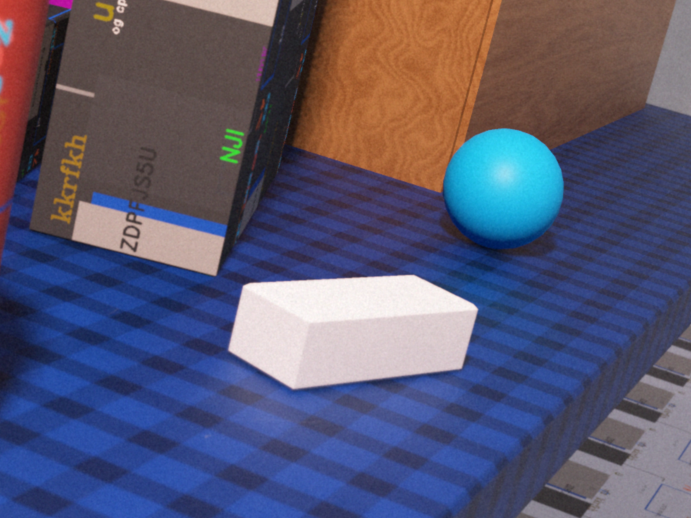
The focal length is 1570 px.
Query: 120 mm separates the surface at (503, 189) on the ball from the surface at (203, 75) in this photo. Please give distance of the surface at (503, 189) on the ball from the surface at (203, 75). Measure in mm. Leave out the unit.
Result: 120
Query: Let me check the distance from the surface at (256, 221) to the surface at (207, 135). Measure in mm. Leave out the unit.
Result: 72
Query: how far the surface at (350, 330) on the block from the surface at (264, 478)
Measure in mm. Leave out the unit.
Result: 56
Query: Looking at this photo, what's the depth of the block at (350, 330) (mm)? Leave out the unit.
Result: 316
